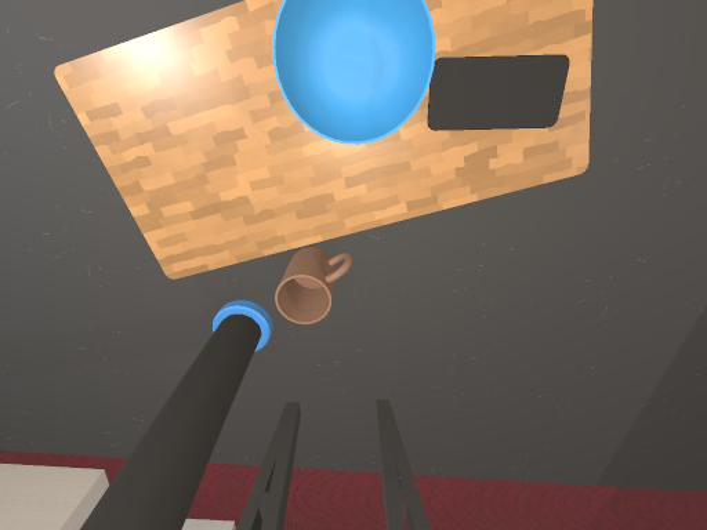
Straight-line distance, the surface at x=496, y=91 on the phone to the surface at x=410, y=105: 0.111 m.
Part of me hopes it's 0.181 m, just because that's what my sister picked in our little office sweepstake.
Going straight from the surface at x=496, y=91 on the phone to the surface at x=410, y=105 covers 0.111 m.
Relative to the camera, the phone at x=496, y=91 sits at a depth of 0.367 m.
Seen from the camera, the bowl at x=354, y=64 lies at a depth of 0.36 m.
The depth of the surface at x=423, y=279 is 0.473 m.
